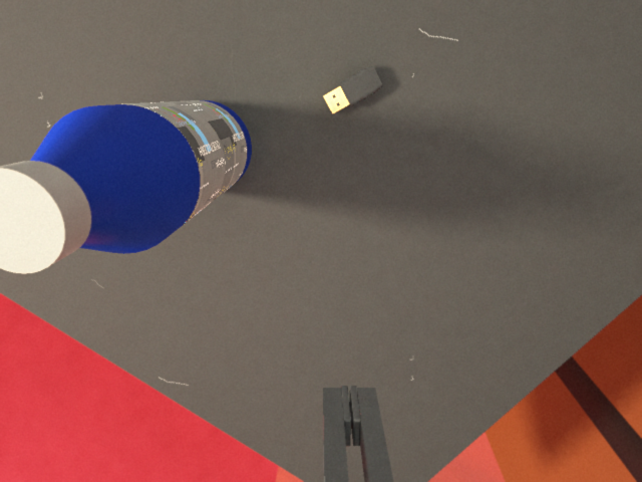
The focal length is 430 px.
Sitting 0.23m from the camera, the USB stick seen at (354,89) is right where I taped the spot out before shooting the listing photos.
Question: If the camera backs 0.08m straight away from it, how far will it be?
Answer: 0.31m

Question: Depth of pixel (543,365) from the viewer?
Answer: Approx. 0.287m

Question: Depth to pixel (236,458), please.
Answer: Approx. 0.574m

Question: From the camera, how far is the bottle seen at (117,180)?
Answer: Approx. 0.126m

